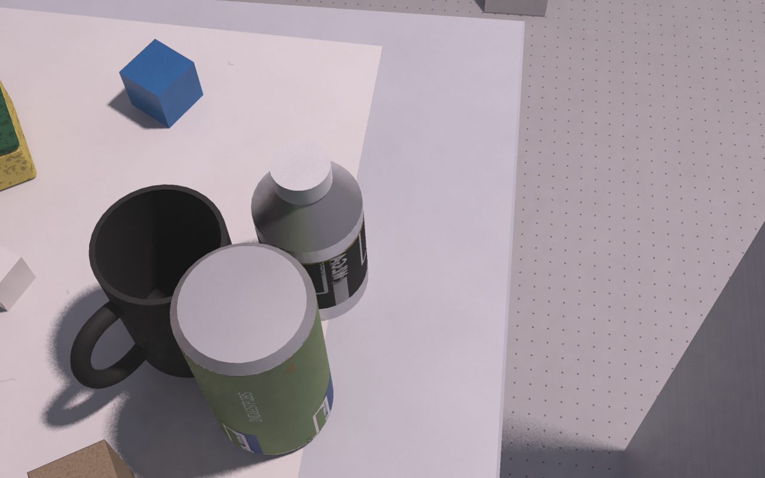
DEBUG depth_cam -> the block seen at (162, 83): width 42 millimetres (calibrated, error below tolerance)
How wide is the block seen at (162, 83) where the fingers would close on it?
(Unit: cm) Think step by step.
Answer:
True size = 4.2 cm (given)
There's nothing to calculate: the width is 4.2 cm.
